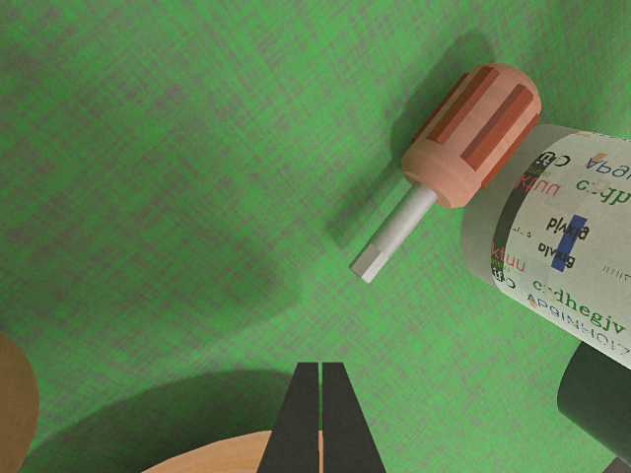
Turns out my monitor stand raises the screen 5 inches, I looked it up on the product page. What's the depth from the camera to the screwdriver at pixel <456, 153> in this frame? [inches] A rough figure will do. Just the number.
5
